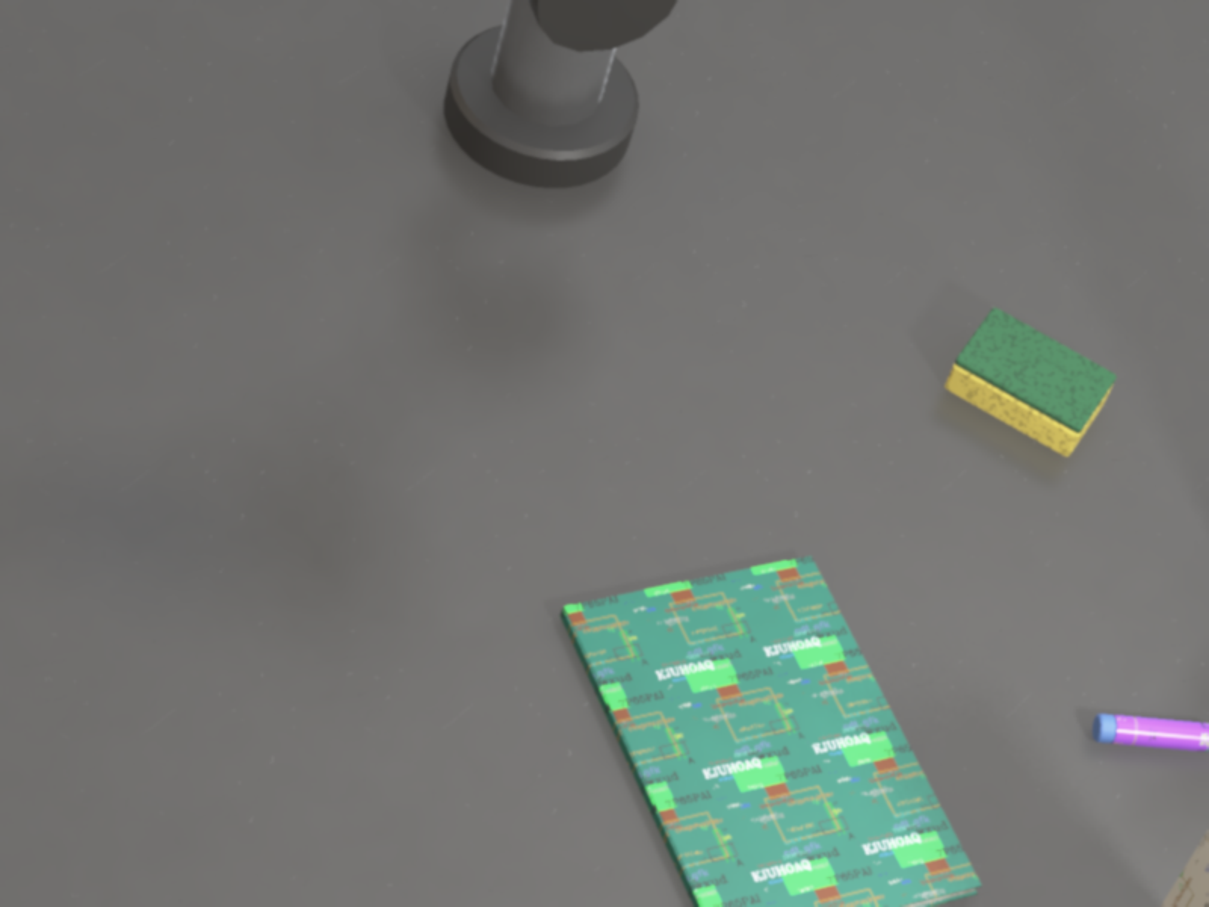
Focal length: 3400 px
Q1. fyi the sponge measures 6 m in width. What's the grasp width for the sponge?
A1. I think there's been a mix-up: it looks like 6 cm, not 6 m.

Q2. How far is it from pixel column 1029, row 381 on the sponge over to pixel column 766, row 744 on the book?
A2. 34 cm

